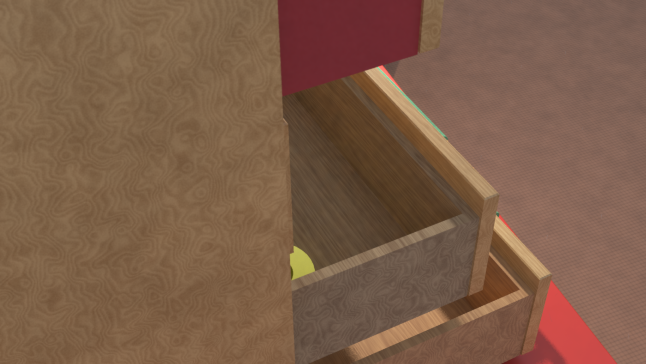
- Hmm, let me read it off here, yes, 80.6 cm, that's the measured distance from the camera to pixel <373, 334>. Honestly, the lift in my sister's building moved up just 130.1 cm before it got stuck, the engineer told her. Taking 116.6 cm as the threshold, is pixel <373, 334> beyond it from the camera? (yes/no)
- No
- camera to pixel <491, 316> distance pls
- Around 89.1 cm
